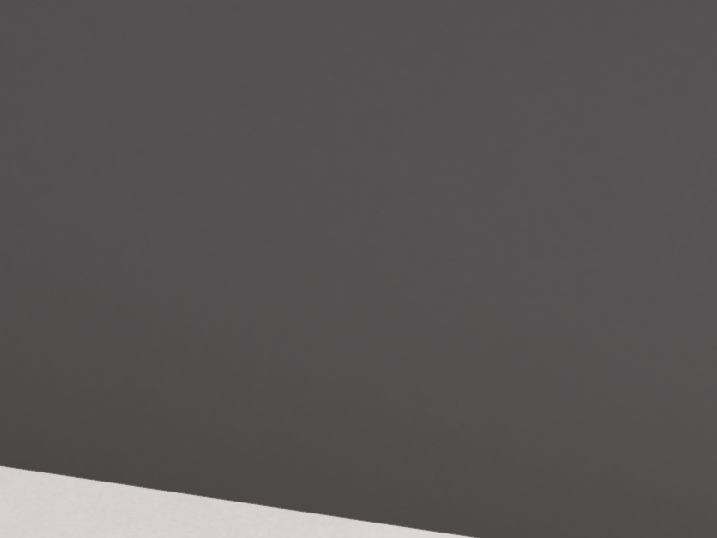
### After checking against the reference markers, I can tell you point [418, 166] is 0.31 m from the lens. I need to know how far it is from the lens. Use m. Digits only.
0.31

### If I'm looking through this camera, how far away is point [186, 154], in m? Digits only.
0.317

